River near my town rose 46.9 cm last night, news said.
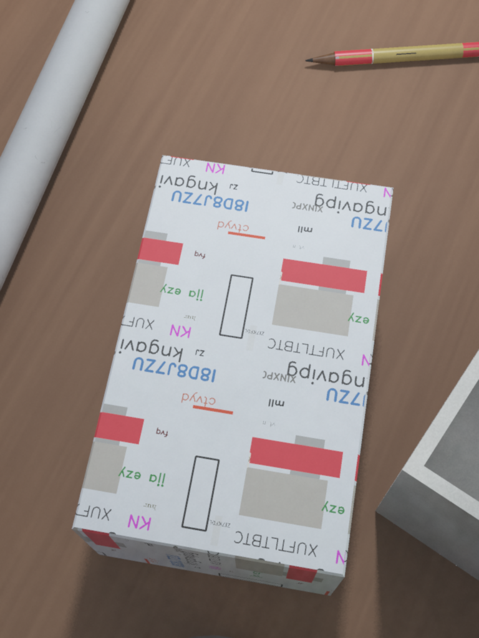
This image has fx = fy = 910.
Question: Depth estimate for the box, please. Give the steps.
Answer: Actual span ≈ 9.6 cm
Edges: (113, 356), (366, 392)
Span in pixels = √((366 − 113)² + (392 − 356)²) = 256 px
Distance from the camera = focal length × actual span / span in pixels = 910 × 9.6 / 256 = 34.1 cm
